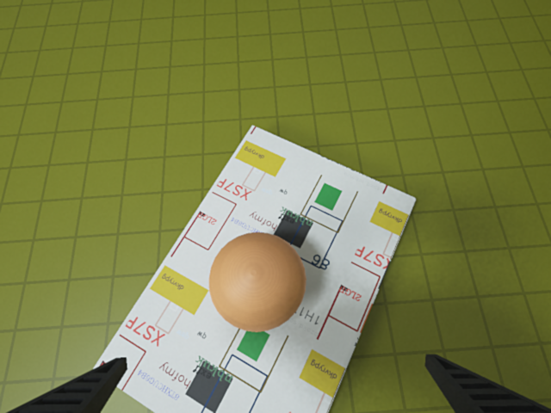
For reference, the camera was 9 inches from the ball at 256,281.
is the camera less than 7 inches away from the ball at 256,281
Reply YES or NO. NO
